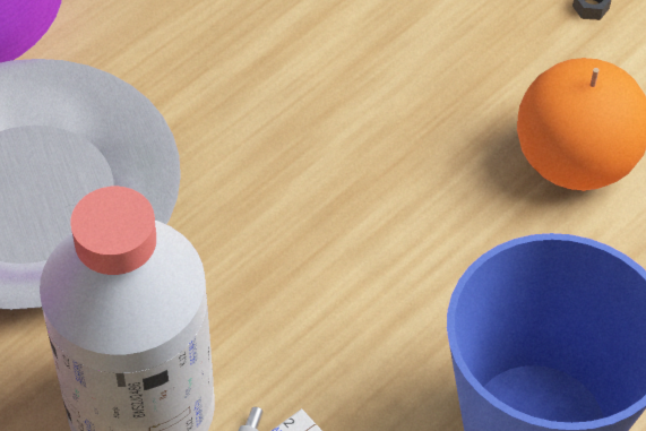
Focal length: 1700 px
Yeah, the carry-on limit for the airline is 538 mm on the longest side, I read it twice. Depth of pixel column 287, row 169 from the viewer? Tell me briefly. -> It's 789 mm away.
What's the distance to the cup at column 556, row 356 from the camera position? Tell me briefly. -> Roughly 719 mm from the viewpoint.
